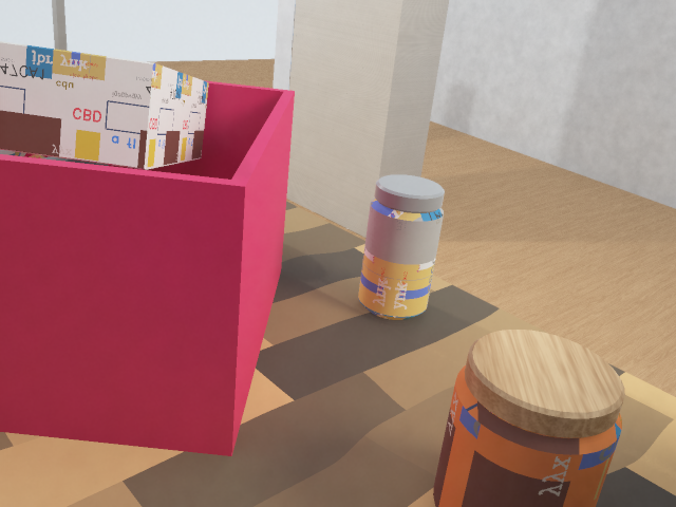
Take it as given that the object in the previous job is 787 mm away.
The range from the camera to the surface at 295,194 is 2697 mm.
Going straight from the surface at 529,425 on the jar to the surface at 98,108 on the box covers 297 mm.
